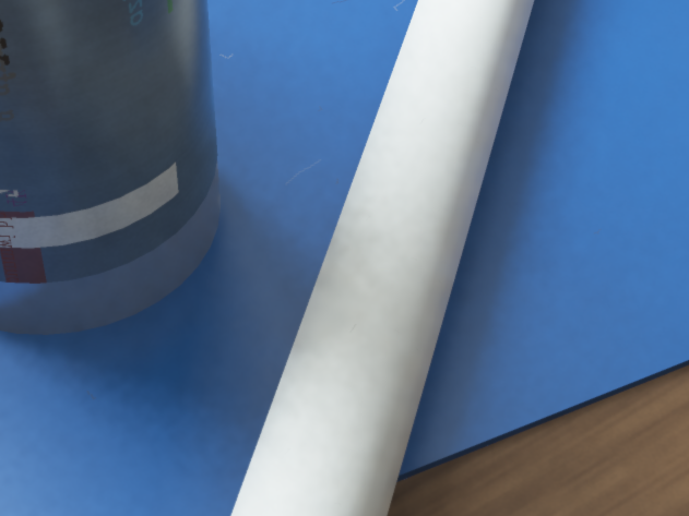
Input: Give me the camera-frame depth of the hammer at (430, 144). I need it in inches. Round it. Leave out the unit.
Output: 13
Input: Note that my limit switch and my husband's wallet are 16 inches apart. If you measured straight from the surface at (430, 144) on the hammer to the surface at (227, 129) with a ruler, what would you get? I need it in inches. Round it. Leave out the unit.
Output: 2
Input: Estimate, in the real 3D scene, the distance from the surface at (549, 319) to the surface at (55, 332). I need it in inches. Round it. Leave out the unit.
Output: 4
